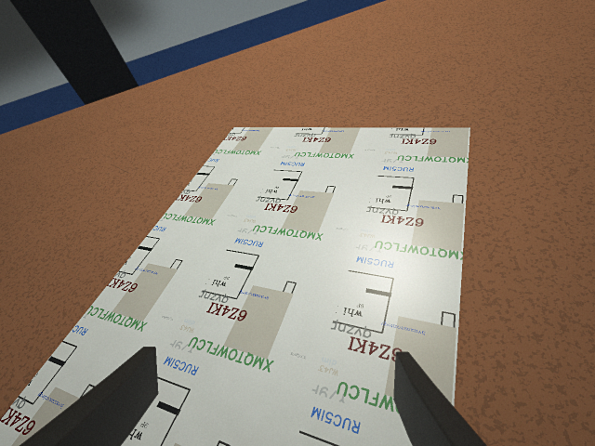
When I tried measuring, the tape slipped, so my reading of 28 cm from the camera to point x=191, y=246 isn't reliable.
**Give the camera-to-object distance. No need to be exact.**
~23 cm

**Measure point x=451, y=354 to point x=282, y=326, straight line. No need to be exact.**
~8 cm

